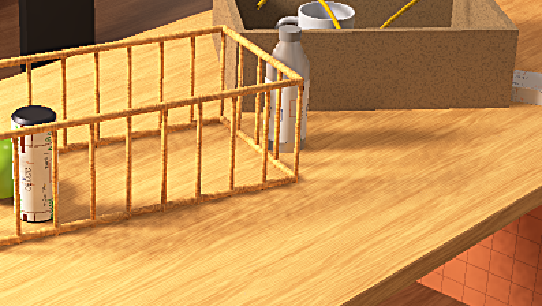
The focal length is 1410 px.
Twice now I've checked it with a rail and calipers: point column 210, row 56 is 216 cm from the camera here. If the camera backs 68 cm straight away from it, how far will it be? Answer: 284 cm
